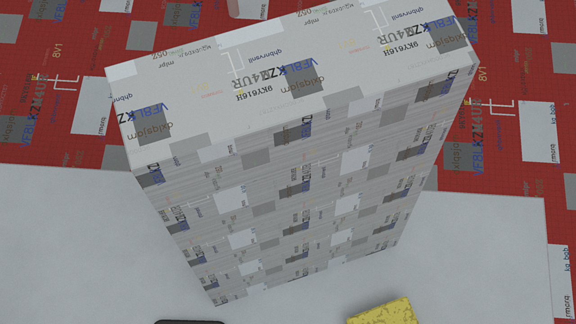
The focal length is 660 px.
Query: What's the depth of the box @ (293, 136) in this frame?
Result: 331 millimetres
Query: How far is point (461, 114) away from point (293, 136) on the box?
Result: 1341 millimetres
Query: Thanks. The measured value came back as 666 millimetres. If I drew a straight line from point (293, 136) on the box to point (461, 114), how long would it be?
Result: 666 millimetres
